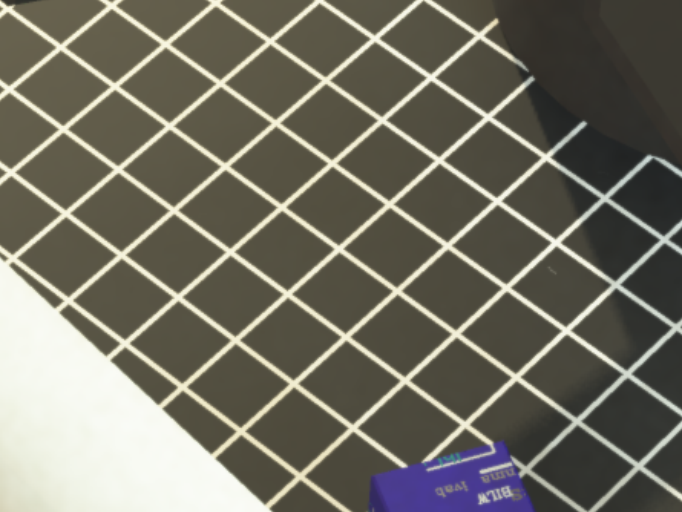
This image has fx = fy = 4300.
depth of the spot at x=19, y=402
82.5cm
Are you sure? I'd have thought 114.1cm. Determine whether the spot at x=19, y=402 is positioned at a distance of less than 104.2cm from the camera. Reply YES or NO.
YES
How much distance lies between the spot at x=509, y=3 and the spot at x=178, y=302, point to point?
14.5cm
